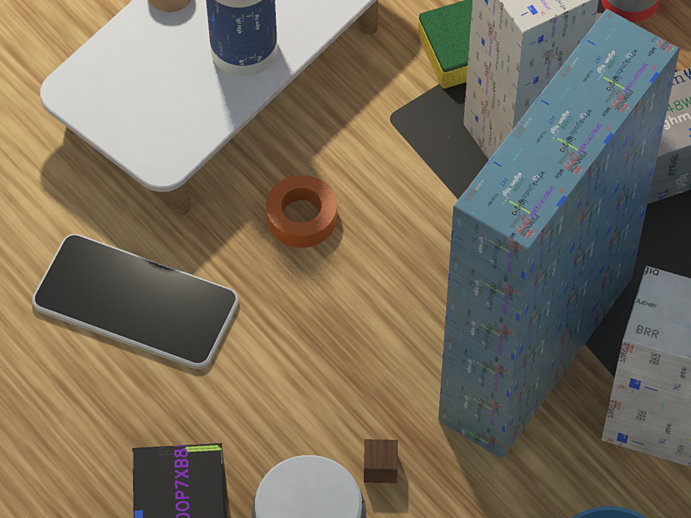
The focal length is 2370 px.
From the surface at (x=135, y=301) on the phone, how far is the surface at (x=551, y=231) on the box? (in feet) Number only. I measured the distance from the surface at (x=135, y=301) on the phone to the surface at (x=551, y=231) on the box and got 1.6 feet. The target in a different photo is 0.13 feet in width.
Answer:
1.6
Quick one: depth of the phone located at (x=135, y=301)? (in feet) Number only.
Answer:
6.8
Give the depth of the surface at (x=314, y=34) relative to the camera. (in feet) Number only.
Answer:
7
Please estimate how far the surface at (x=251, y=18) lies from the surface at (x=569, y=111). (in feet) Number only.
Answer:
1.3
